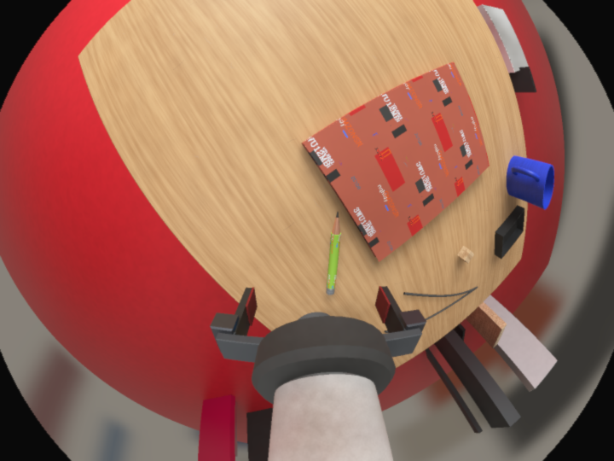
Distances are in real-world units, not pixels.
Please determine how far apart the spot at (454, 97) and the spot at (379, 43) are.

about 4.5 inches

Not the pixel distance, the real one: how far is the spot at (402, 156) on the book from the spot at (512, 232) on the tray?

about 15.4 inches

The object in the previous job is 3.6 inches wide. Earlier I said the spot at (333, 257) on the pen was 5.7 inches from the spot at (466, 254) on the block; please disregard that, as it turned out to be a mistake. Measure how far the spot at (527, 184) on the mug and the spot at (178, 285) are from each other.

about 58.7 inches

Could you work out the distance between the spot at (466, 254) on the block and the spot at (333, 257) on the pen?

about 9.2 inches

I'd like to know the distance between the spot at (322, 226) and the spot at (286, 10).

about 9.5 inches

